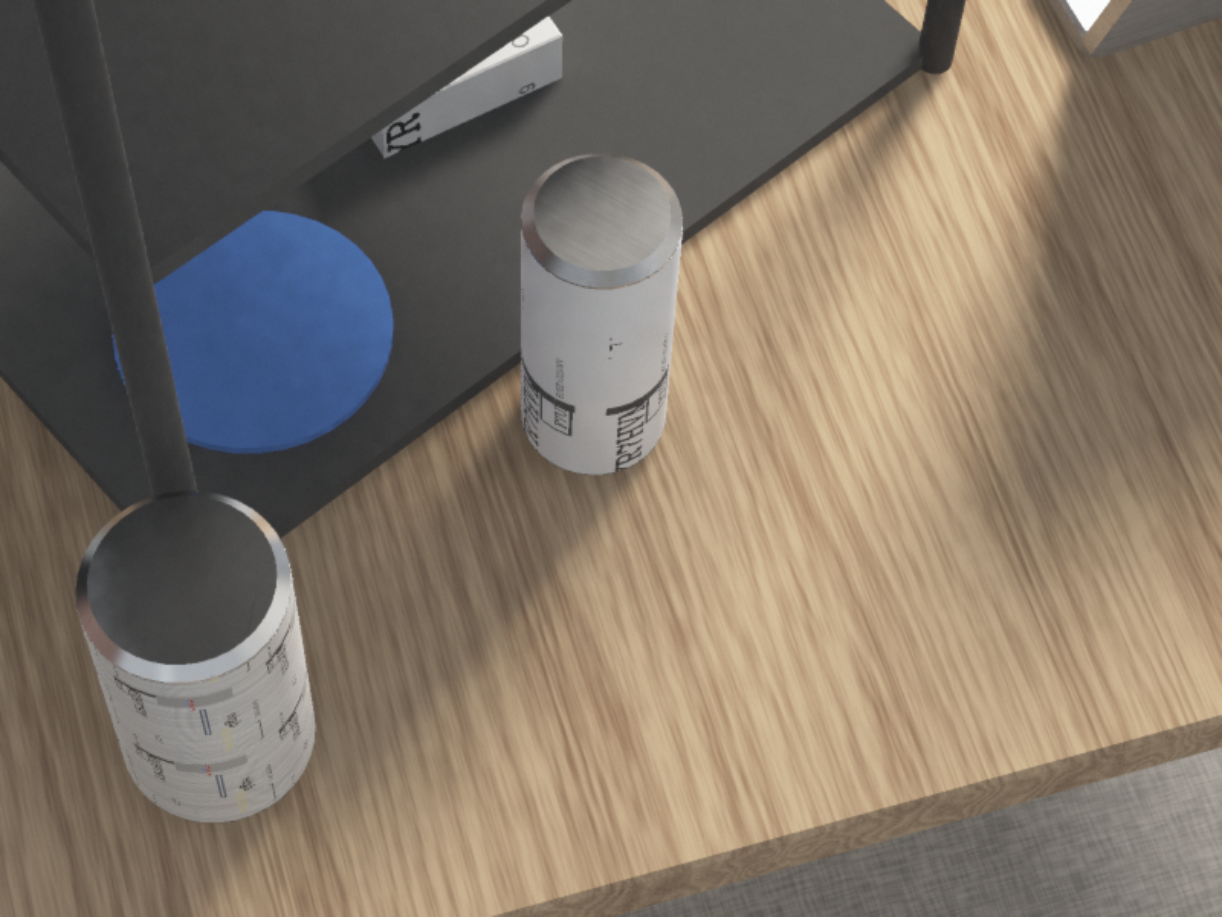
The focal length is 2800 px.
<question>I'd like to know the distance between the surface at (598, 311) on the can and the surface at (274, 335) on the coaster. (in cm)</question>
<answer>Around 16 cm.</answer>
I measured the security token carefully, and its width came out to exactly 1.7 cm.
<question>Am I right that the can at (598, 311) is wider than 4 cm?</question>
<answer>yes</answer>
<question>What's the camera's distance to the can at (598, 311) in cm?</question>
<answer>That's 92 cm.</answer>
